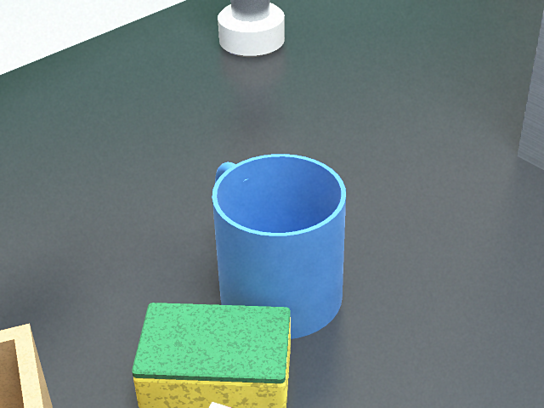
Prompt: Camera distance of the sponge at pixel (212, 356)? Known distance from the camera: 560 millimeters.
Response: 560 millimeters.

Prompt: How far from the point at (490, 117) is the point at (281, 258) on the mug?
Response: Around 350 millimeters.

